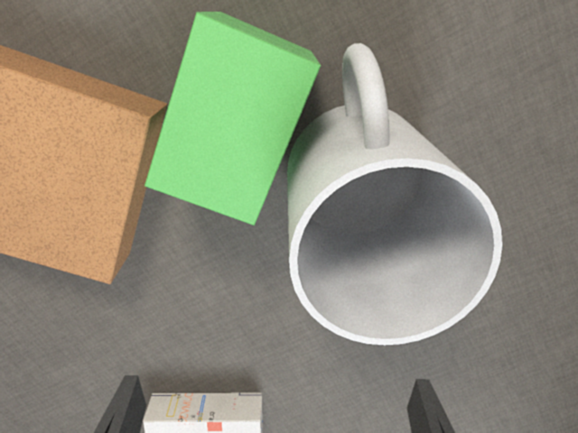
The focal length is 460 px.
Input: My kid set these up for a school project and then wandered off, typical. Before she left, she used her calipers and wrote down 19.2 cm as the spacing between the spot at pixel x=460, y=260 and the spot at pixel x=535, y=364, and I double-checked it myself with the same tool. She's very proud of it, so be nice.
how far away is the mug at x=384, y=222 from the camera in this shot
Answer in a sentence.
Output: That's 29.2 cm.
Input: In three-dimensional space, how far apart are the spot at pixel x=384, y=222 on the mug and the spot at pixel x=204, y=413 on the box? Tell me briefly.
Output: 18.8 cm
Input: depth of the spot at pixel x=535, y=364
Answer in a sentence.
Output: The camera is 34.5 cm from the spot at pixel x=535, y=364.
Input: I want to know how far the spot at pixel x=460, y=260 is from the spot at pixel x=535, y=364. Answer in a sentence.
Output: I get 19.2 cm.
